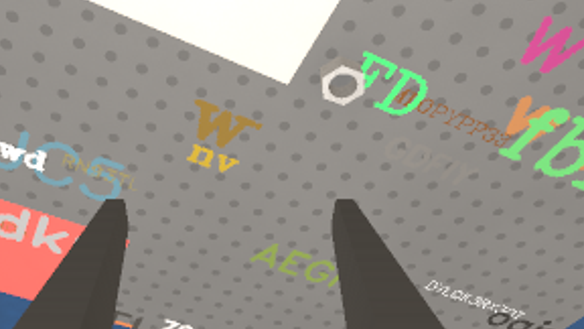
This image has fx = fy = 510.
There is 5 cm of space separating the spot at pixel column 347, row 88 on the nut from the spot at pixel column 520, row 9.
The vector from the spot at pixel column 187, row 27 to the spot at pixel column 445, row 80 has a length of 7.7 cm.
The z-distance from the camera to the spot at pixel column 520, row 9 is 14.1 cm.
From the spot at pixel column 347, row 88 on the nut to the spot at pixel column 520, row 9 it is 5 cm.
